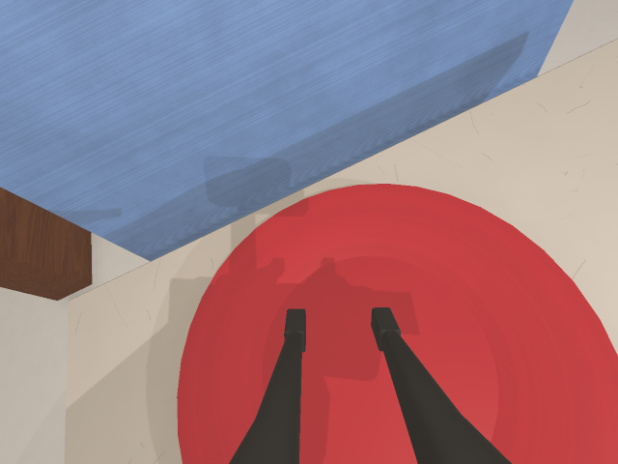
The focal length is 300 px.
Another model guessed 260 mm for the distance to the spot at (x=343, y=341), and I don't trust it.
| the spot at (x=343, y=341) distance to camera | 189 mm |
